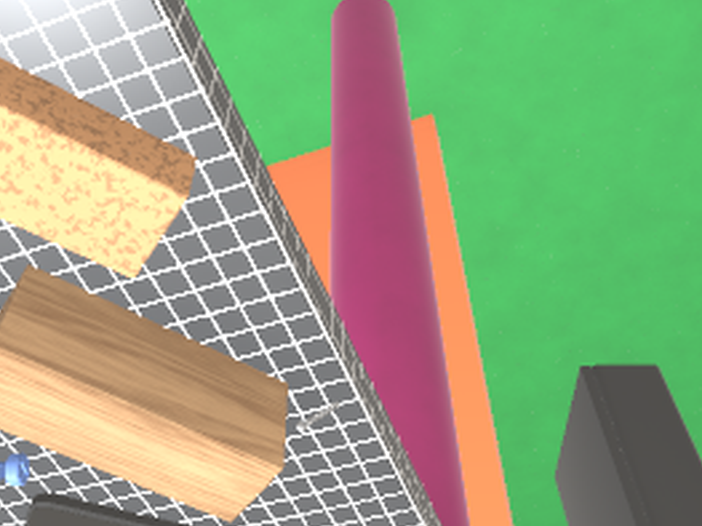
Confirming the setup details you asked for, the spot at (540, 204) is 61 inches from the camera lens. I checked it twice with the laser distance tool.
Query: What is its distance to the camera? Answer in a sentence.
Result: The distance between the lens and the spot at (540, 204) is 61 inches.
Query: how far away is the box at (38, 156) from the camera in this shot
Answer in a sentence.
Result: Seen from the camera, the box at (38, 156) lies at a depth of 13.1 inches.
